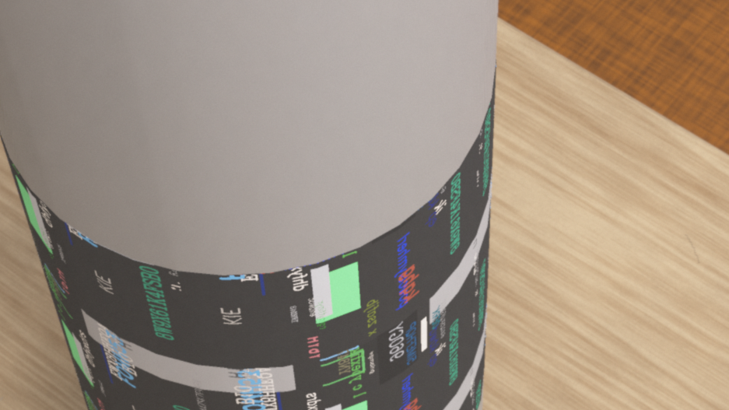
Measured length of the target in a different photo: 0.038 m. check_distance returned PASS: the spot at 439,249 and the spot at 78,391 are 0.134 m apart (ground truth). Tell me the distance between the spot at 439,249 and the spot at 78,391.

I get 0.134 m.

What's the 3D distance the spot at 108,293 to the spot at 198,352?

0.015 m

